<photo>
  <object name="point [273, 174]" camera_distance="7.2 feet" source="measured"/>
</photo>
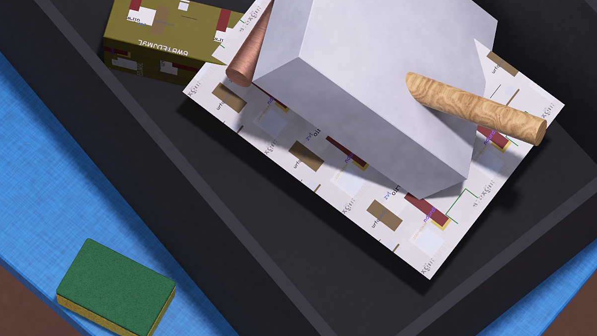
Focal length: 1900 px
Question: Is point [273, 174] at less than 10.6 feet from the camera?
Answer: yes

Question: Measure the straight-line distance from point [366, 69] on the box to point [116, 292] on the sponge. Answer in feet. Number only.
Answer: 1.2

